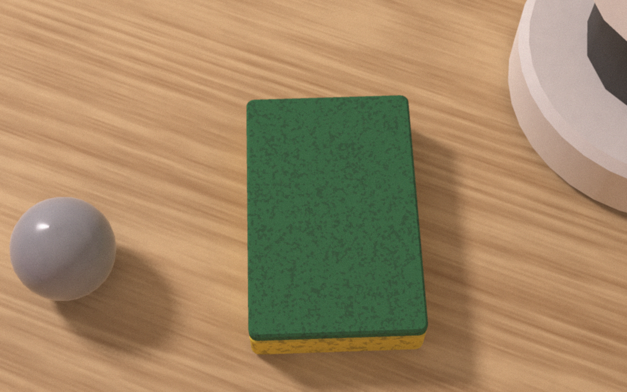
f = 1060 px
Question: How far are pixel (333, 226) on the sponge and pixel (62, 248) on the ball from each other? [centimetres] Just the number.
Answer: 10.9

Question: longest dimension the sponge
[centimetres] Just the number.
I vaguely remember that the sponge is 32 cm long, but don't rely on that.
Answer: 11.1

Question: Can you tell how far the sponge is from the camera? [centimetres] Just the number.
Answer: 43.6

